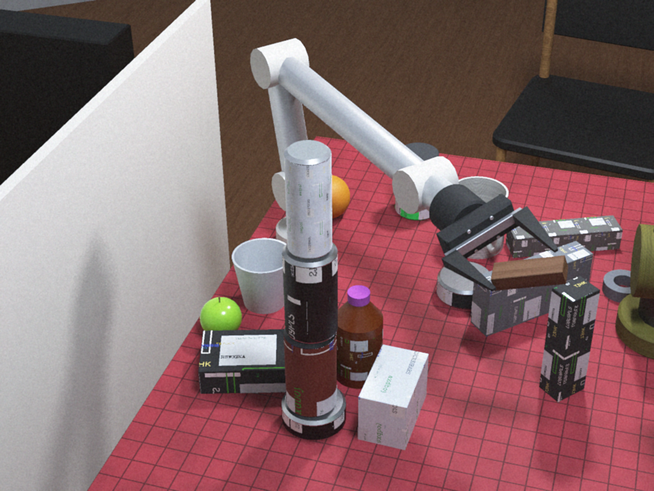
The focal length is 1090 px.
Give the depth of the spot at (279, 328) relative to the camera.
Somewhere near 5.3ft.

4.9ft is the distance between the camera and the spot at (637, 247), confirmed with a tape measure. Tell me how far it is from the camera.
The camera is 4.9ft from the spot at (637, 247).

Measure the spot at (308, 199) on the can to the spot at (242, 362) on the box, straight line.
I get 1.1ft.

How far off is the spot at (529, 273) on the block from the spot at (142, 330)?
It comes to 2.9ft.

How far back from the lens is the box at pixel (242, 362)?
4.8ft from the camera.

